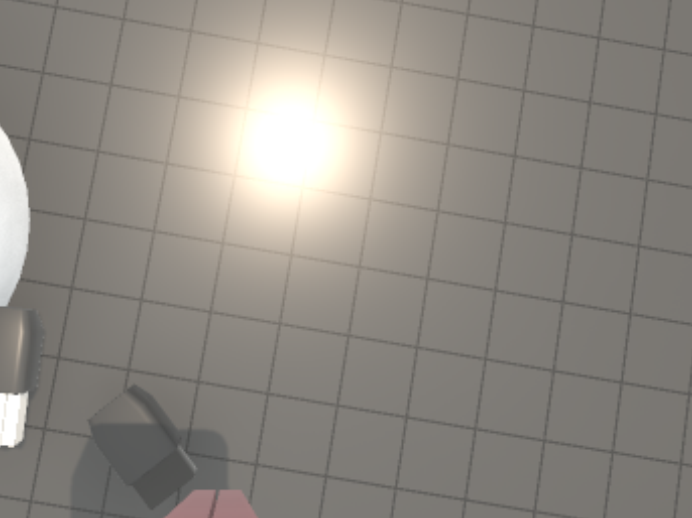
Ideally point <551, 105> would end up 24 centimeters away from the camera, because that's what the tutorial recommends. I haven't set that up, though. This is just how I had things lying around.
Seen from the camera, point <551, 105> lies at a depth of 19.6 centimeters.
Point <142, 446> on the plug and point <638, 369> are 15.2 centimeters apart.
